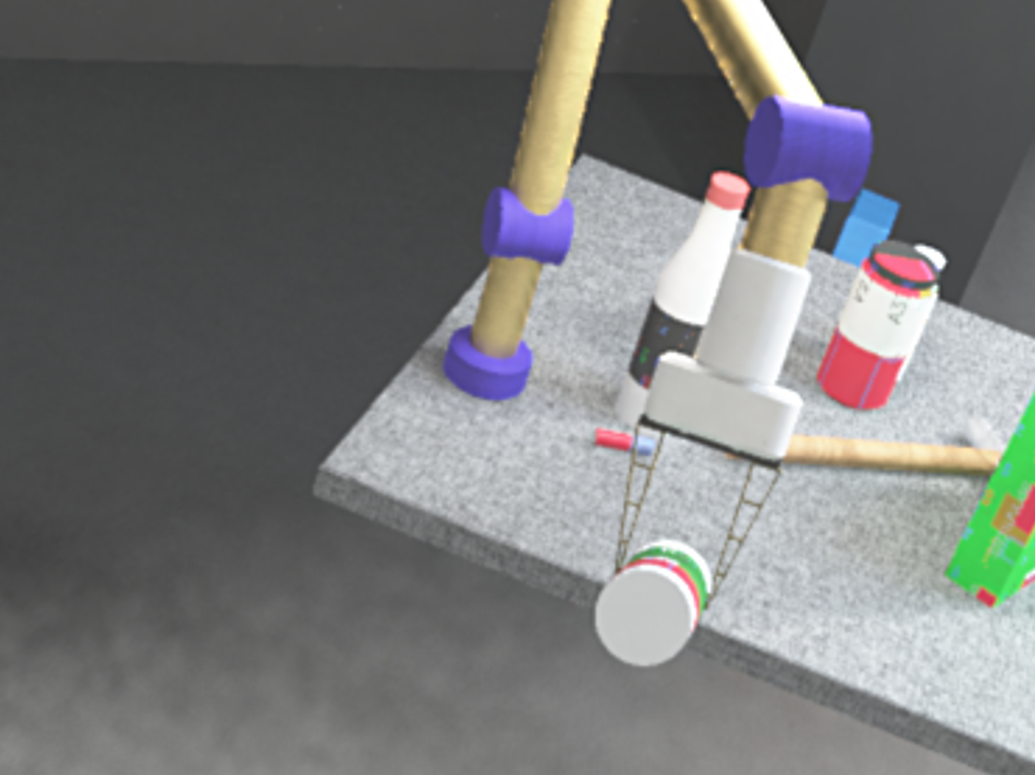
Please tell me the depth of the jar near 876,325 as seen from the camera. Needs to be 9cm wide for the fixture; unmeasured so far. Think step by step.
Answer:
Actual span: about 6.9 cm
Endpoints: (842, 309), (911, 340)
Span in the image = sqrt((911 - 842)^2 + (340 - 309)^2) = 76 px
Focal length: about 1890 px
Distance from the camera = focal length * actual span / span in the image = 1890 * 6.9 / 76 = 171.6 cm
